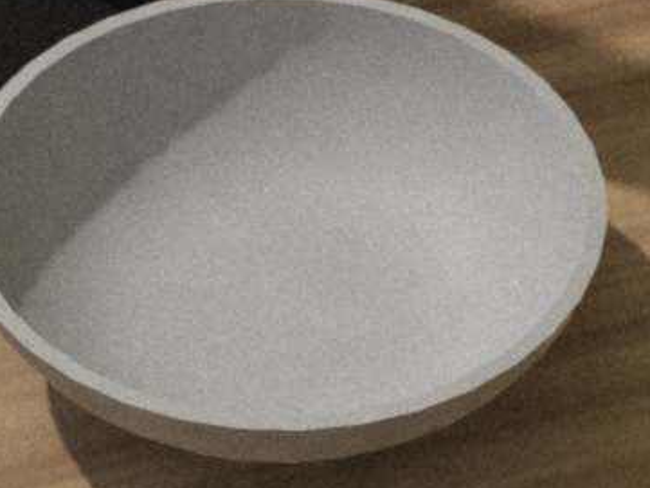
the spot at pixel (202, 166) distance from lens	602 mm
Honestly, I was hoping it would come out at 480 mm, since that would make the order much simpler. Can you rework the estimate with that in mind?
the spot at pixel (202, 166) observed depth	602 mm
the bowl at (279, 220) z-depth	596 mm
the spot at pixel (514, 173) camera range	589 mm
